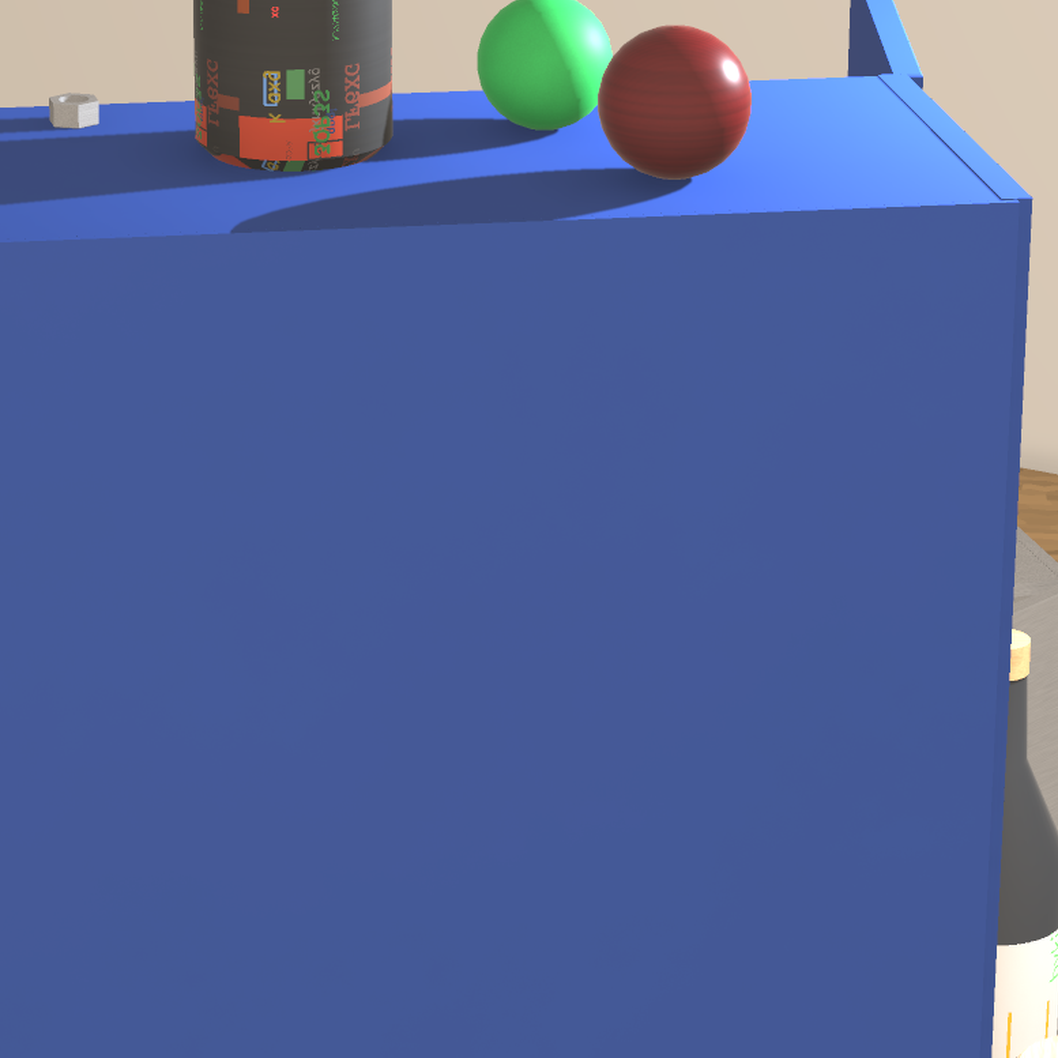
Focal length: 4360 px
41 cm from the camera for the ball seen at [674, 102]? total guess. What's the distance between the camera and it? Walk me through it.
Physical size ≈ 6.0 cm
Edges: (606, 136), (742, 68)
Size in the image = √((742 - 606)² + (136 - 68)²) = 152 px
Distance = focal length × physical size / size in the image = 4360 × 6.0 / 152 = 172.1 cm
